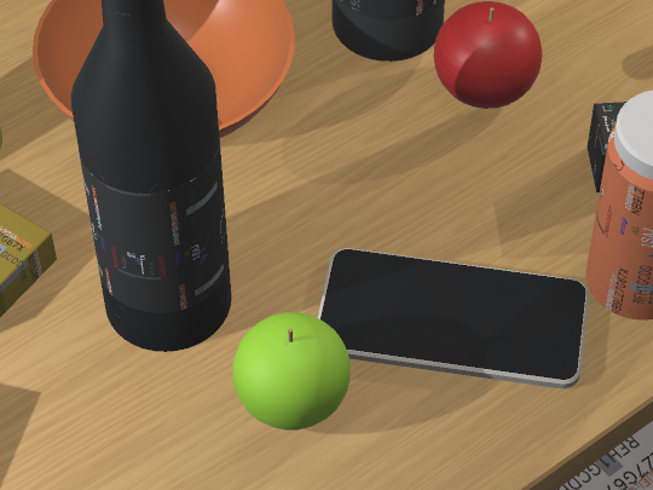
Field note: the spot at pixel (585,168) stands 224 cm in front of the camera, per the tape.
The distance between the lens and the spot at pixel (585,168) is 224 cm.
